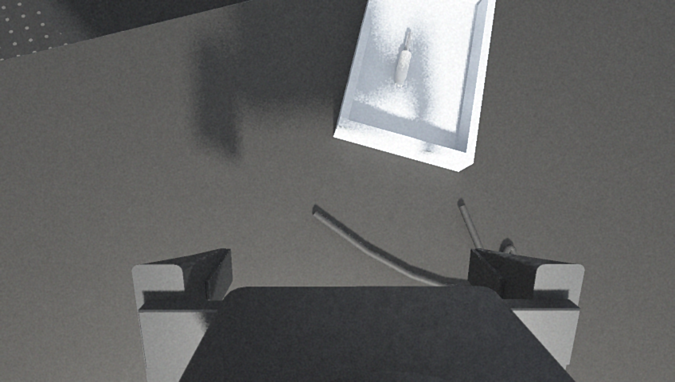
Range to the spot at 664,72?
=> It's about 294 millimeters away.
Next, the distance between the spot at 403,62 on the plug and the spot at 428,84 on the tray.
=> About 25 millimeters, straight-line.
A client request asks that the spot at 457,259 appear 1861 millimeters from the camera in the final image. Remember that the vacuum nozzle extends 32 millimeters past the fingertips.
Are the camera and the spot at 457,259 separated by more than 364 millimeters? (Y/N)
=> N.
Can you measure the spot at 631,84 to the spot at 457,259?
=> It comes to 213 millimeters.
